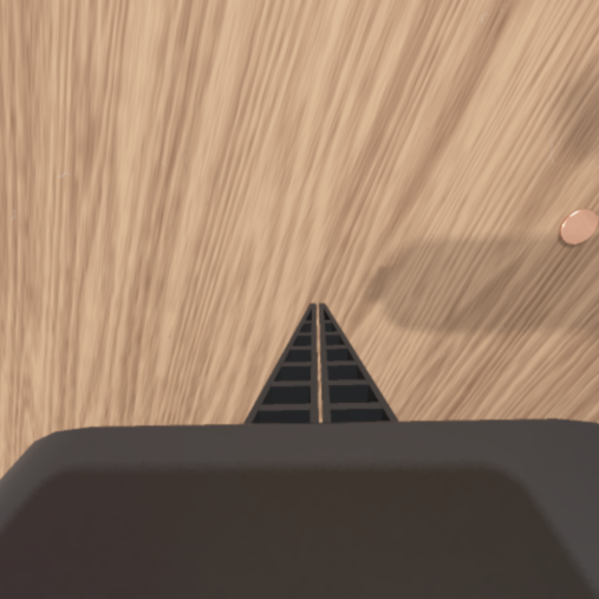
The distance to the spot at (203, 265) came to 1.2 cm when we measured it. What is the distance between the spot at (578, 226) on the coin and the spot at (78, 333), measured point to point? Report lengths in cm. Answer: ~30.2 cm
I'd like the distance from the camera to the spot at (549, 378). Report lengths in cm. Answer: ~21 cm
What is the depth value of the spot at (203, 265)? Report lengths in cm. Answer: It looks closer to 18 cm, so I'd double-check that 1.2 cm.
